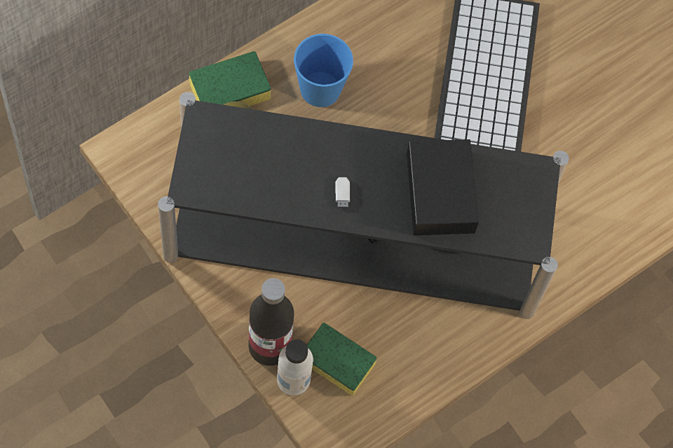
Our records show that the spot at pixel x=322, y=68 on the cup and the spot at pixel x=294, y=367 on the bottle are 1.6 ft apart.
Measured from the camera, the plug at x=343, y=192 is 7.3 ft away.
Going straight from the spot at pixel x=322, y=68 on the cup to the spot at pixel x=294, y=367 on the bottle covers 1.6 ft.
